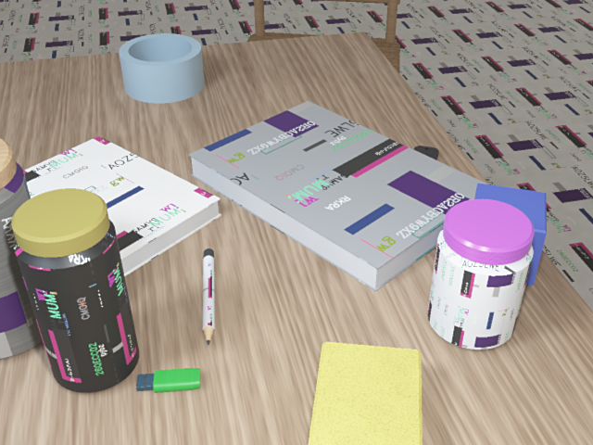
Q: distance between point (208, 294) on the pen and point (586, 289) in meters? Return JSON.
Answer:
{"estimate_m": 1.545}
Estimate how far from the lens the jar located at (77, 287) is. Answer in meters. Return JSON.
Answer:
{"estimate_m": 0.438}
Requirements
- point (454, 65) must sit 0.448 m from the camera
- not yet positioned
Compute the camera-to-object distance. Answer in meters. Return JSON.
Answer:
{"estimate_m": 3.01}
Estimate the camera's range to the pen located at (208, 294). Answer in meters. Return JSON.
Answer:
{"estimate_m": 0.568}
